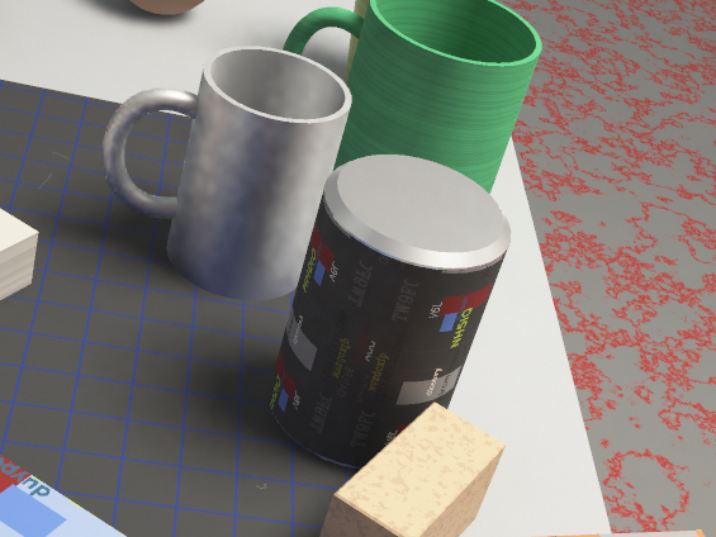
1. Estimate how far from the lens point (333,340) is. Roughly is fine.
Estimated at 0.53 meters.
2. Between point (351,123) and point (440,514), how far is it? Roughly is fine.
Around 0.26 meters.
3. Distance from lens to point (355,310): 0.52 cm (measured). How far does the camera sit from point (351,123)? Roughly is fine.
0.69 meters, roughly.
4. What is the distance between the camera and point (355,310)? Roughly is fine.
It looks closer to 0.52 meters, so I'd double-check that 0.52 cm.
